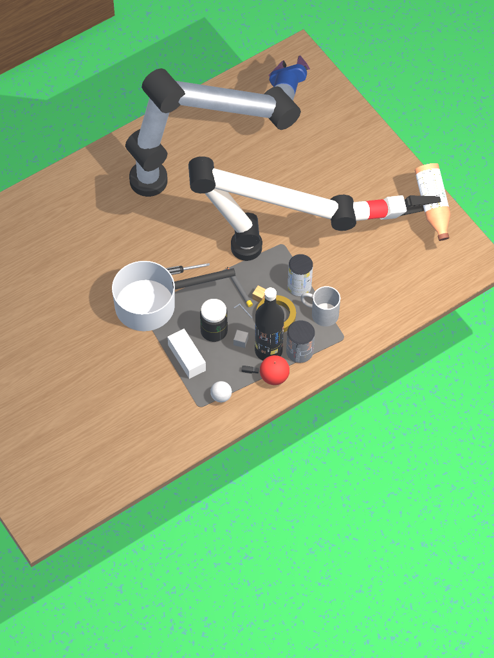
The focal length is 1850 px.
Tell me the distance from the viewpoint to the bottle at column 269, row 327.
4.84 m
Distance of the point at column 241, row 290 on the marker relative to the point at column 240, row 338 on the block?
0.16 m
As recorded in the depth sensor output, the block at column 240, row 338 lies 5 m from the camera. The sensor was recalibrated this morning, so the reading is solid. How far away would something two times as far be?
10 m
